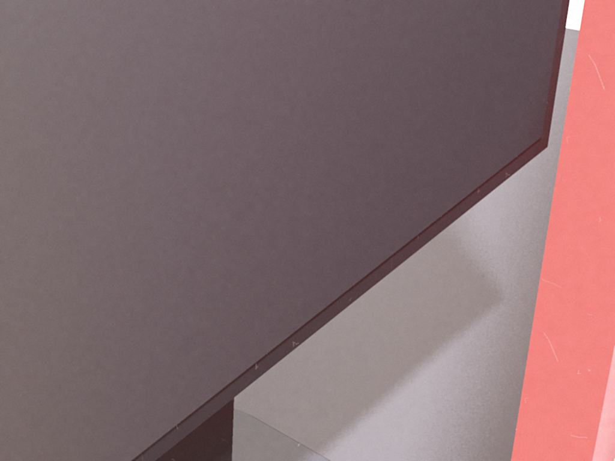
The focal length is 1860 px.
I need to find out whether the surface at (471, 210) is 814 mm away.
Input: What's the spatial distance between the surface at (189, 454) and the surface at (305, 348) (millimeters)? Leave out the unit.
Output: 214
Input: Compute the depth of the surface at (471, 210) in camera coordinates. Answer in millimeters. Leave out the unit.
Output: 1094
